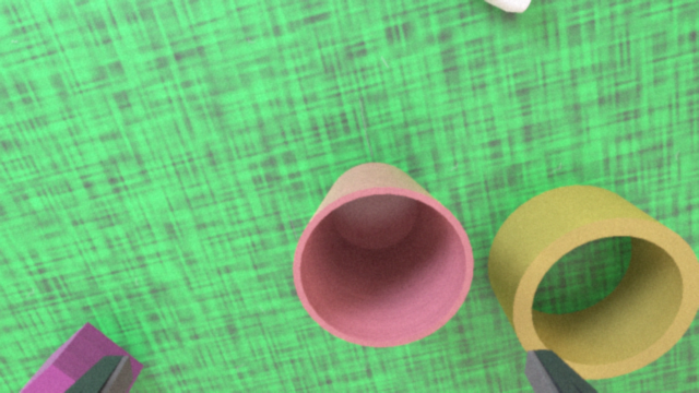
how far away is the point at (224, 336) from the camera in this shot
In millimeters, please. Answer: ~314 mm.
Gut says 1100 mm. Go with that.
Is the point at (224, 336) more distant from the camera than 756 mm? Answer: No.
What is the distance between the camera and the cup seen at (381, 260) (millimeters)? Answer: ~279 mm.
